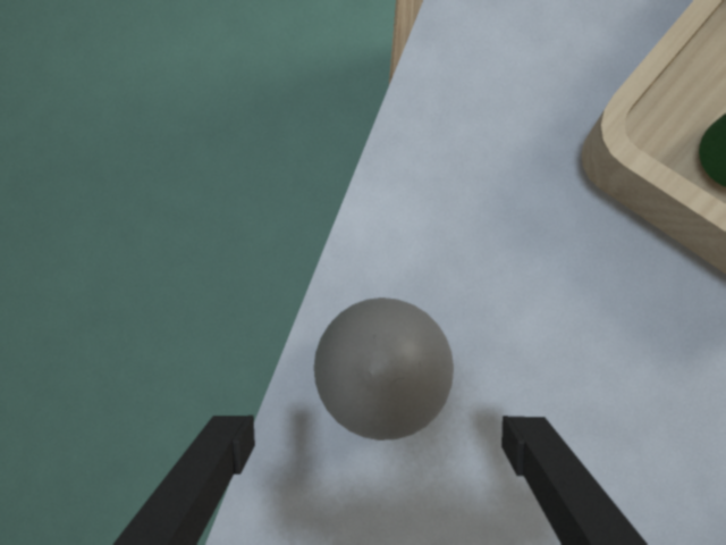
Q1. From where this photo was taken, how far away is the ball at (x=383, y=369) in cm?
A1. It's 15.4 cm away.

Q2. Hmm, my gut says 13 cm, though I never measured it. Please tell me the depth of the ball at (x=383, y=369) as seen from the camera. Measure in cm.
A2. 15.4 cm or so.

